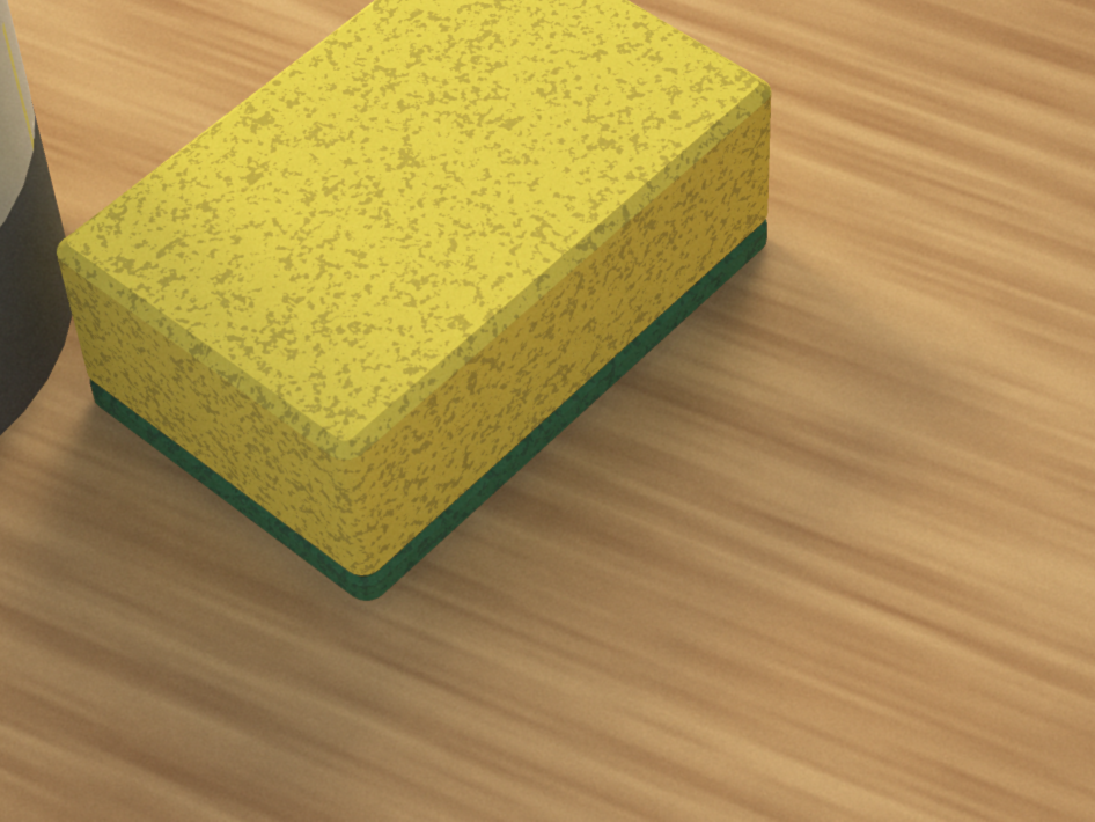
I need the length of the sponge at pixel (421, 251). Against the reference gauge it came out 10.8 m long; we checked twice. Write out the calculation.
10.8 m can't be right, so I'll go by the picture.
Distance ~ 47.5 cm
Edge pixels: (173, 462), (659, 19)
Size in pixels = sqrt((659 - 173)**2 + (462 - 19)**2) = 658 px
Focal length ~ 2900 px
Physical size = distance * size in pixels / focal length = 47.5 * 658 / 2900 = 10.8 cm
